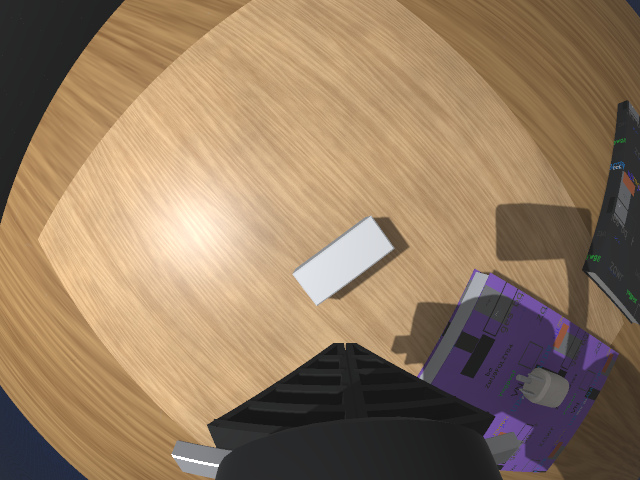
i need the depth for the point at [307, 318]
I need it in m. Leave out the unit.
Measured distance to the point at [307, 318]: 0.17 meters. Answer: 0.17
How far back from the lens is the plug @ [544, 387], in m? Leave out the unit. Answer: 0.132
